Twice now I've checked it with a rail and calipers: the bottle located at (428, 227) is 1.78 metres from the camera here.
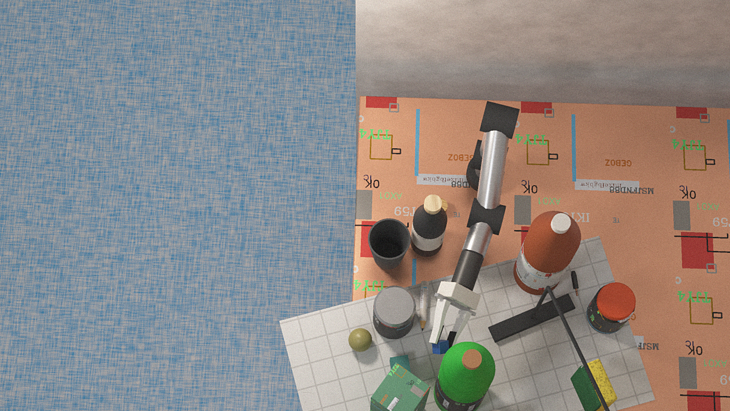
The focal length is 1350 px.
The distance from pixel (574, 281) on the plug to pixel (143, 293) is 0.96 metres.
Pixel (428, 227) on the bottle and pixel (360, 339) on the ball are 0.18 metres apart.
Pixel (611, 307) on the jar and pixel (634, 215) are 0.19 metres apart.
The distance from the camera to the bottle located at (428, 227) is 1.78 metres.
